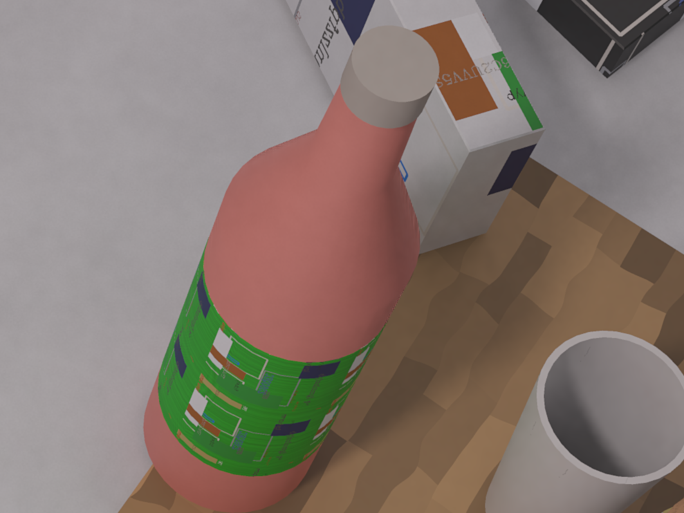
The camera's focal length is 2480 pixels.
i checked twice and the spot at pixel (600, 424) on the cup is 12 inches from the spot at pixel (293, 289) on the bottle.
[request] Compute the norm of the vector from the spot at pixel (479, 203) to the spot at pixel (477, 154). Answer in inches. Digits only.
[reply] 3.1
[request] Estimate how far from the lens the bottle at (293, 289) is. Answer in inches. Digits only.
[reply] 48.8
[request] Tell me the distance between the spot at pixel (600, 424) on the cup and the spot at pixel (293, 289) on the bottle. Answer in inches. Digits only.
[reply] 12
